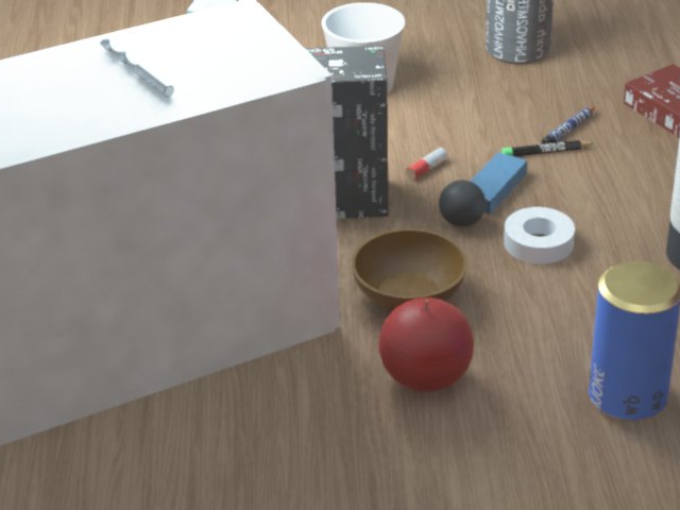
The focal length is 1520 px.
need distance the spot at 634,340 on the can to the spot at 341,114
Approximately 38.2 centimetres.
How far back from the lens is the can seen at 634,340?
Approximately 119.9 centimetres.
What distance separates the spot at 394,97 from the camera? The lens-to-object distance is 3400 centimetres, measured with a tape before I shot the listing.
3400 centimetres can't be right. It looks like about 168.5 centimetres.
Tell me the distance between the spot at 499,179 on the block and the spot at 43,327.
Approximately 51.9 centimetres.
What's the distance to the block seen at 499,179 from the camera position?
Approximately 151.8 centimetres.
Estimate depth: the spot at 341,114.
Approximately 142.8 centimetres.
